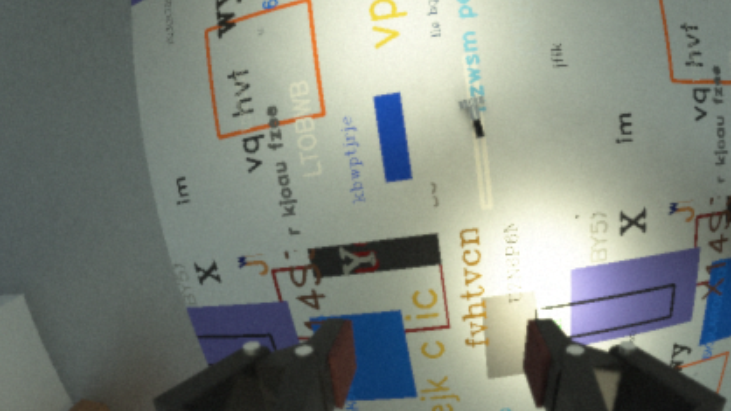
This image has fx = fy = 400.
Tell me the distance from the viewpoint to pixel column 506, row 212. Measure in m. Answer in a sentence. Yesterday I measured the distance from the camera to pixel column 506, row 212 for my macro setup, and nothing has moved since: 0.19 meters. Pixel column 506, row 212 is at a depth of 0.19 meters.
